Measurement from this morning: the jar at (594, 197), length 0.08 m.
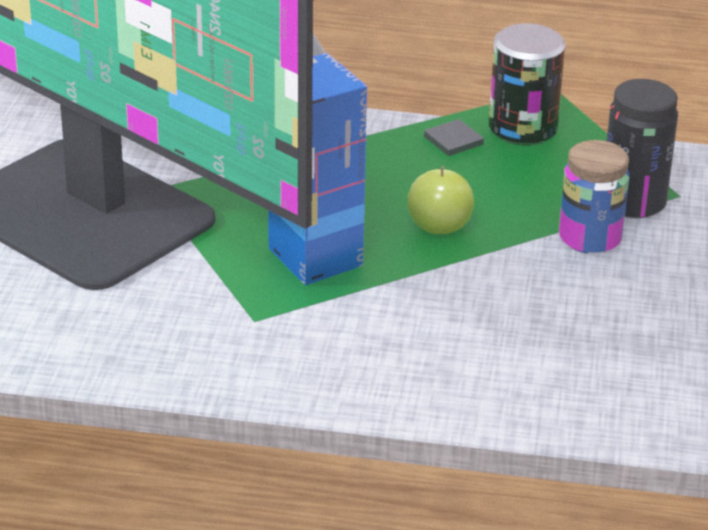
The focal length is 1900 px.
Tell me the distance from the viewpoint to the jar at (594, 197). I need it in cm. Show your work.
Real span = 8.0 cm (as stated)
Endpoints: (588, 252), (600, 141)
Span in the image = √((600 − 588)² + (252 − 141)²) = 112 px
Distance from the camera = focal length × real span ÷ span in the image = 1900 × 8.0 ÷ 112 = 135.7 cm
